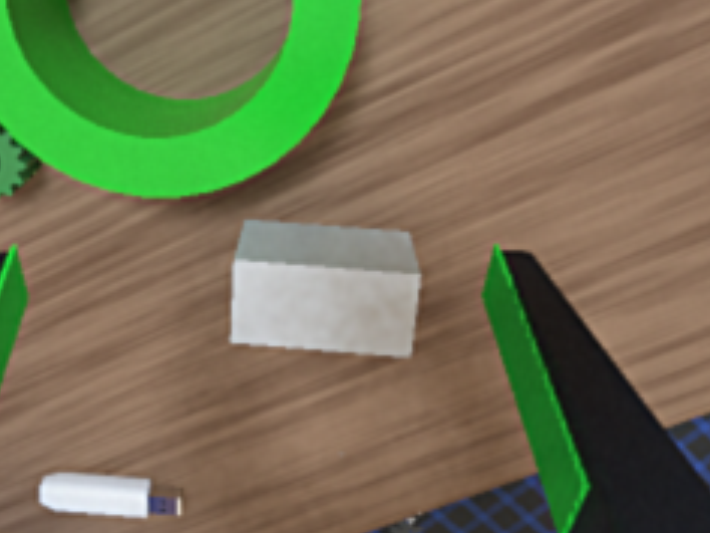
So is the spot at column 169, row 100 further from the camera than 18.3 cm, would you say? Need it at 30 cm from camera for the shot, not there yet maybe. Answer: Yes
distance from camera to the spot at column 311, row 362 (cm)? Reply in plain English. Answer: Close to 28.8 cm.
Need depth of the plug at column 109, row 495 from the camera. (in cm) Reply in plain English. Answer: Roughly 29.8 cm.
